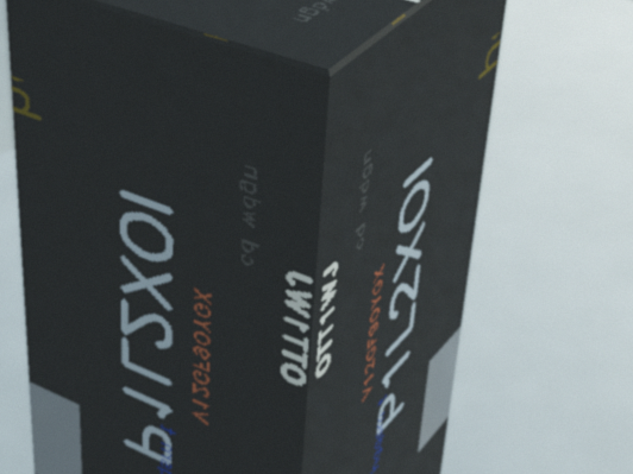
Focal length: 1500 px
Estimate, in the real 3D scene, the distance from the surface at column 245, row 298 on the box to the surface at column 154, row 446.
5.1 centimetres.

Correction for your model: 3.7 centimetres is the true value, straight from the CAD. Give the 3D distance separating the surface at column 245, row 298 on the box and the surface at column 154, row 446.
3.7 centimetres.

